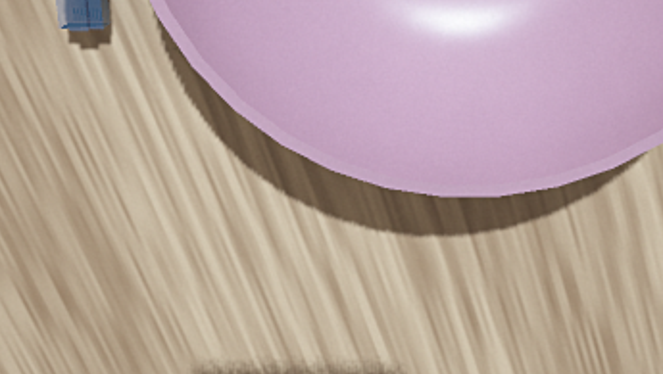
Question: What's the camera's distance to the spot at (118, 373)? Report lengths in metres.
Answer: The spot at (118, 373) sits about 0.311 m away.

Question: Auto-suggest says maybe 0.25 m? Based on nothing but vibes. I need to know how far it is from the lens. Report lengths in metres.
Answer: Around 0.311 m.

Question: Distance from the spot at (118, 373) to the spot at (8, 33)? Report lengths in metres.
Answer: About 0.111 m apart.

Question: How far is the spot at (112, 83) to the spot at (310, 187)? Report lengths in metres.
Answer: My estimate is 0.062 m.

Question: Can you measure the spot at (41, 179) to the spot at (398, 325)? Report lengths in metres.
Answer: approx 0.114 m

